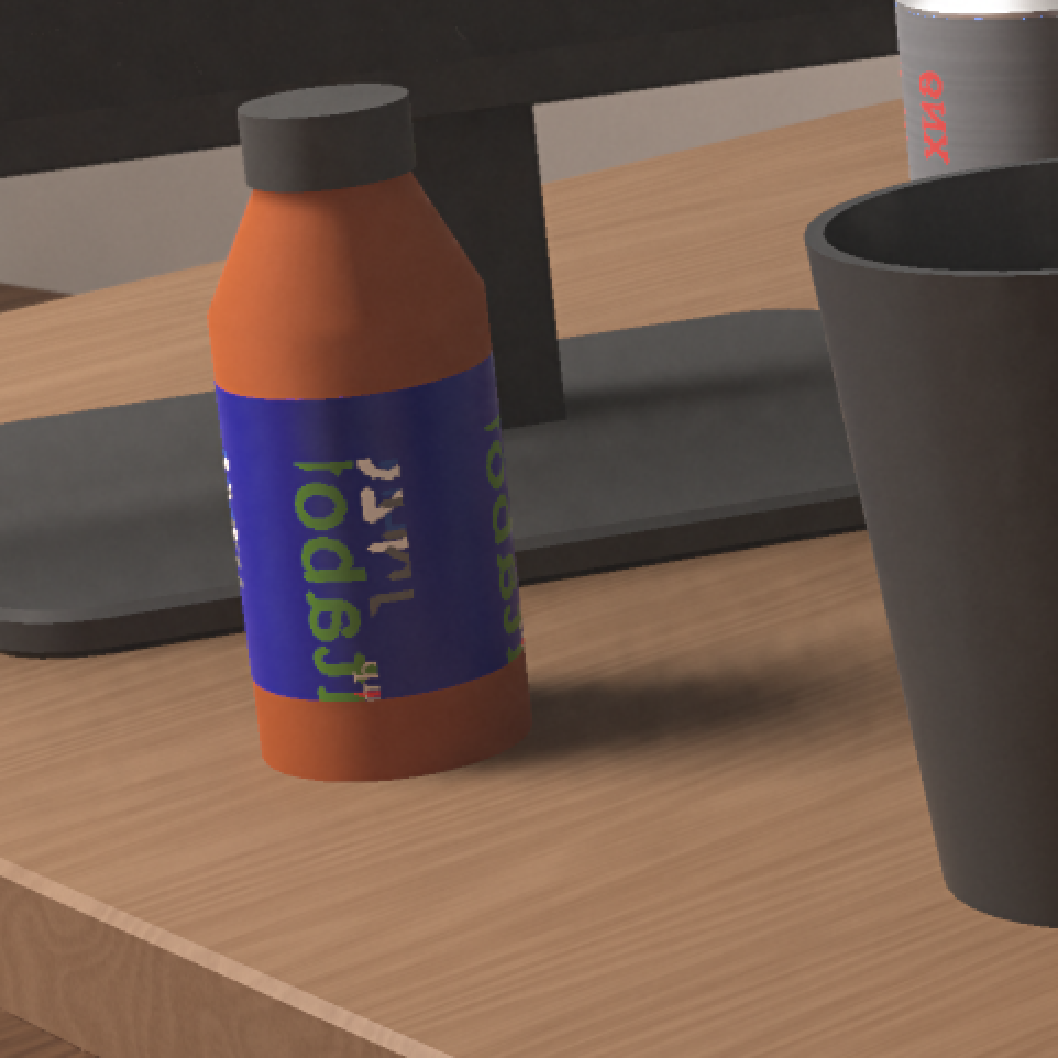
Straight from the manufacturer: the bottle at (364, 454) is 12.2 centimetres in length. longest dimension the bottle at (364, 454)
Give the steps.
Physical span = 12.2 cm (your figure)
There's nothing to calculate: the length is 12.2 cm.
